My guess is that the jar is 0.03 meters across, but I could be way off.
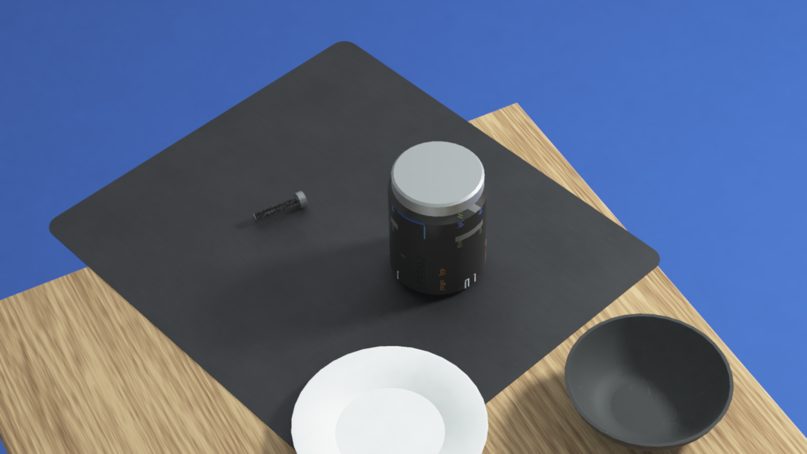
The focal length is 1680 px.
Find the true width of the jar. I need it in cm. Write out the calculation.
Depth ≈ 143.3 cm
Edge pixels: (388, 219), (486, 216)
Size in the image = √((486 - 388)² + (219 - 216)²) = 98 px
Actual size = depth · size in the image / focal length = 143.3 · 98 / 1680 = 8.4 cm
